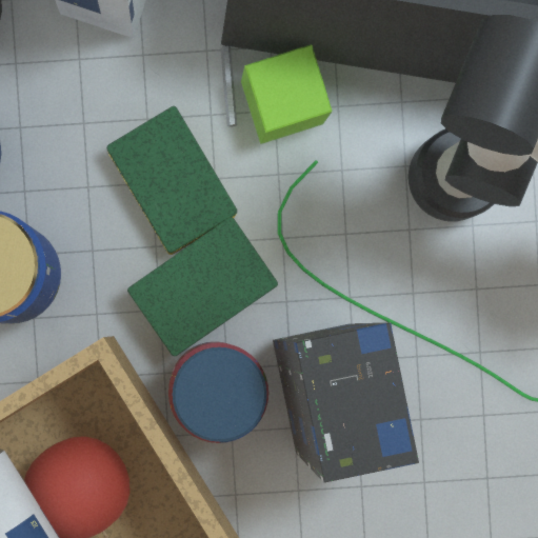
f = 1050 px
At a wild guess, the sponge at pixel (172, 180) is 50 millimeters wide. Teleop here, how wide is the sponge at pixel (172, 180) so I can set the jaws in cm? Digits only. 6.3
